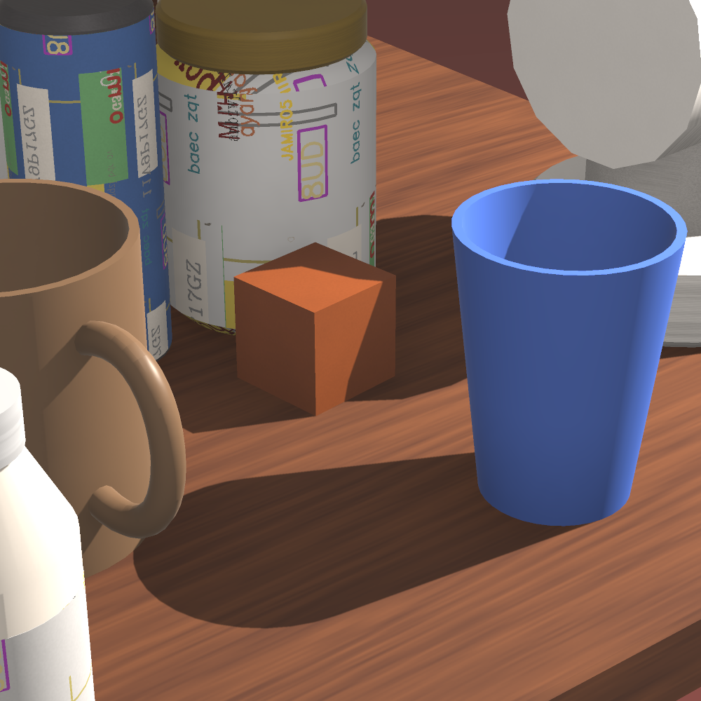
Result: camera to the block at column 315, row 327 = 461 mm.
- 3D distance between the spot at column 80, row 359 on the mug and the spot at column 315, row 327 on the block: 89 mm
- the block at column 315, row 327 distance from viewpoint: 461 mm
